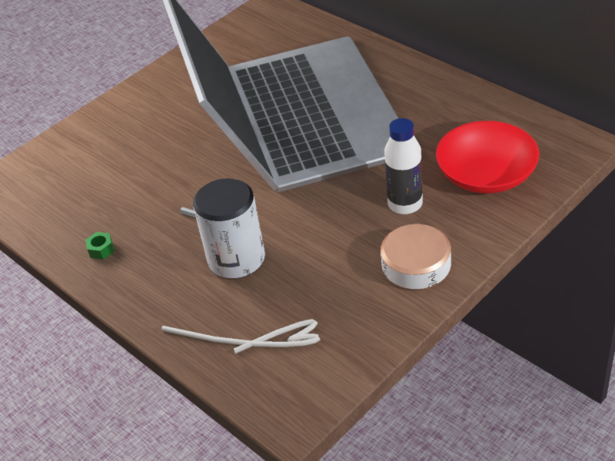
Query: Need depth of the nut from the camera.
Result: Maybe 52 inches.
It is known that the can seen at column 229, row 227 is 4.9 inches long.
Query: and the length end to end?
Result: I'll go with the given 4.9 inches.
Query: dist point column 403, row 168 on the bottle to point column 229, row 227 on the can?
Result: 9.1 inches
